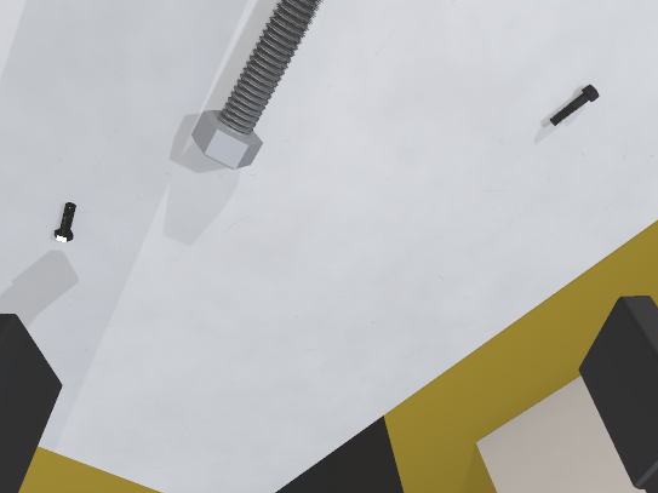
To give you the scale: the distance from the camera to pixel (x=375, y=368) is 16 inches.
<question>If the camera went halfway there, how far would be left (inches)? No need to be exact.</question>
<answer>8</answer>
